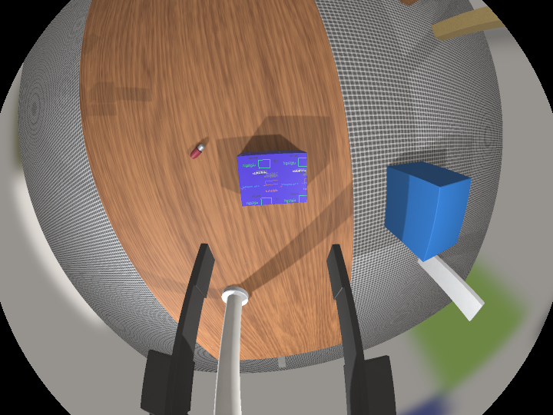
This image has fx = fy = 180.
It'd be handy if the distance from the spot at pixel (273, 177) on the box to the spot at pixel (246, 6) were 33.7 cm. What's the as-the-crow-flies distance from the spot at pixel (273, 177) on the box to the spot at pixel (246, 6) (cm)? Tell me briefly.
About 44.9 cm.
